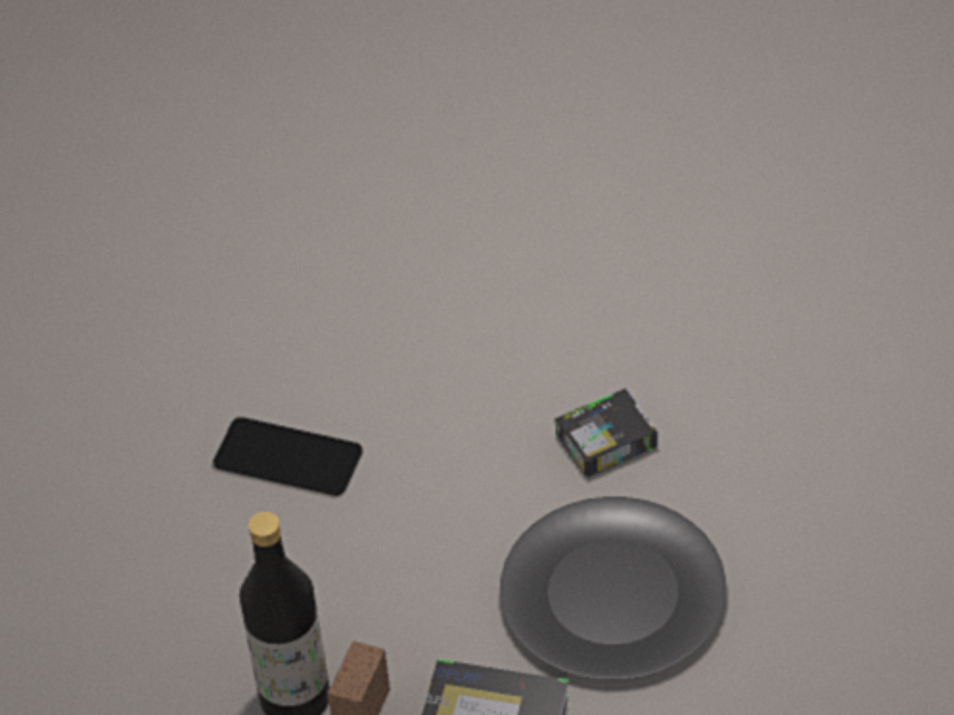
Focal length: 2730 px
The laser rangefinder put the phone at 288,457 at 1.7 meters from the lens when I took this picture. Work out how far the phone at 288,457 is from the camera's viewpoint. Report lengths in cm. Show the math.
Depth = 170.0 cm, as given
No estimate is needed, so the answer is 170.0 cm.
